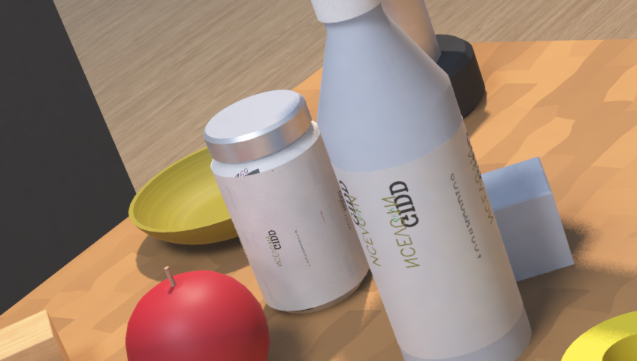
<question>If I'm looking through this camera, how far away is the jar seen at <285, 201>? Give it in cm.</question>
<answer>around 78.9 centimeters</answer>
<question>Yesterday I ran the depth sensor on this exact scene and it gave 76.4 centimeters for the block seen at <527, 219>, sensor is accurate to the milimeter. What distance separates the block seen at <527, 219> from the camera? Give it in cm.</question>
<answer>76.4 centimeters</answer>
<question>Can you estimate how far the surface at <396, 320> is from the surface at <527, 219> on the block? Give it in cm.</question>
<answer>around 9.3 centimeters</answer>
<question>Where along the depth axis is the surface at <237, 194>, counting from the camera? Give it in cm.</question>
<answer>around 79.4 centimeters</answer>
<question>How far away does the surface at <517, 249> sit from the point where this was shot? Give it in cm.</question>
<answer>around 77.1 centimeters</answer>
